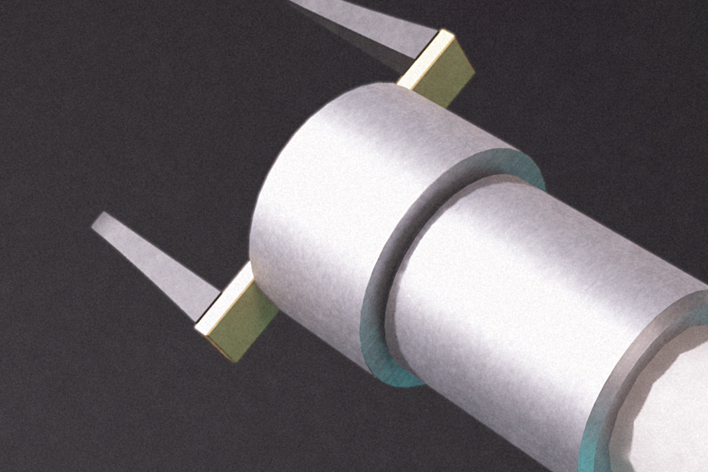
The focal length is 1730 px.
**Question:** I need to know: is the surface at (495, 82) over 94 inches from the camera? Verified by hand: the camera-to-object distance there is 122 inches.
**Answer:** yes

